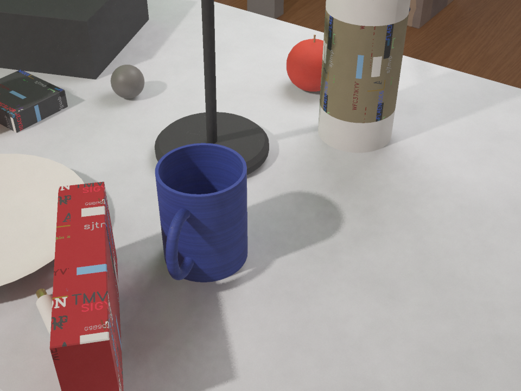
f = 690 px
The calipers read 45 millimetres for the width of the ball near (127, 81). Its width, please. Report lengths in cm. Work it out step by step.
Physical size: about 4.5 cm (from the question)
Answer: 4.5 cm
